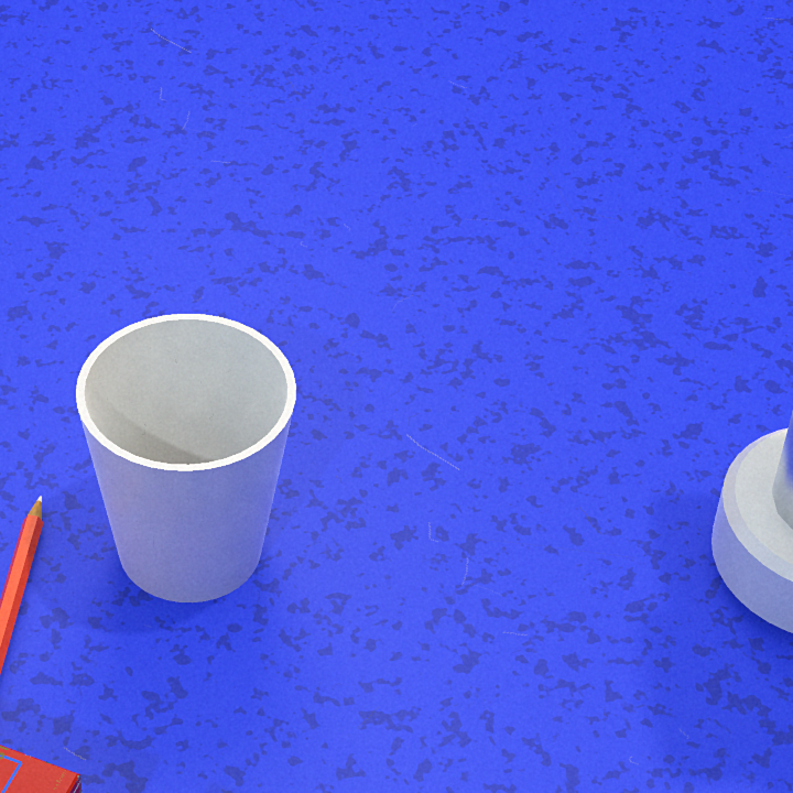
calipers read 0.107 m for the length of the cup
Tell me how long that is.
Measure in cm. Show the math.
True size ≈ 10.7 cm (as stated)
Answer: 10.7 cm
